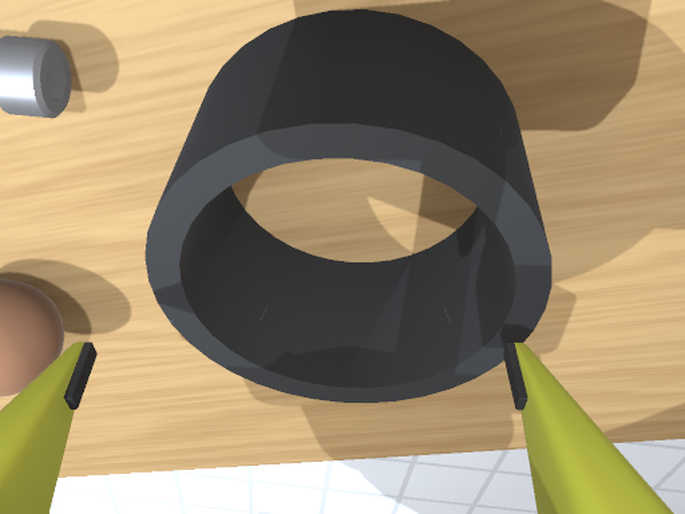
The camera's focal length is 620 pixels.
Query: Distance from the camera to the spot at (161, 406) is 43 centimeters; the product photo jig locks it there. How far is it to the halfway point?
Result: 21.5 centimeters
